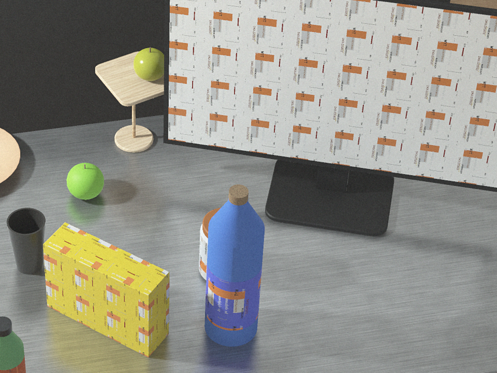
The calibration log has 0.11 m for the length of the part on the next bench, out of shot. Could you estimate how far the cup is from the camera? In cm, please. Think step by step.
Real size ~ 11.5 cm
Edges: (26, 207), (26, 273)
Size in pixels = 273 - 207 = 66 px
Focal length ~ 1500 px
Distance = focal length * real size / size in pixels = 1500 * 11.5 / 66 = 261.4 cm
